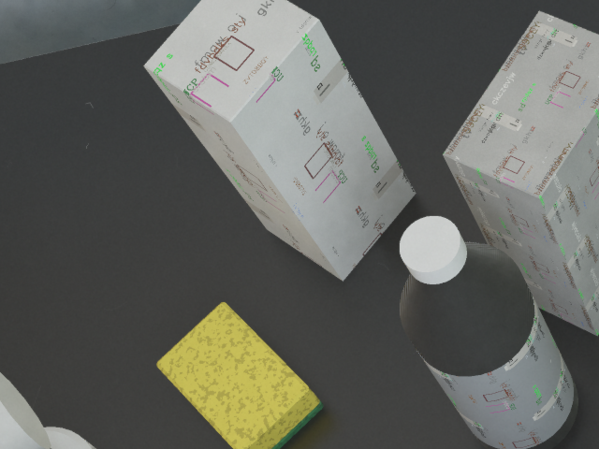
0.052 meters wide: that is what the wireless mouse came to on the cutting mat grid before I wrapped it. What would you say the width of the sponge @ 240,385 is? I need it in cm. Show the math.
Depth ≈ 98.4 cm
Edges: (205, 417), (274, 352)
Size in the image = √((274 − 205)² + (417 − 352)²) = 95 px
Focal length ≈ 1640 px
True size = depth × size in the image / focal length = 98.4 × 95 / 1640 = 5.7 cm
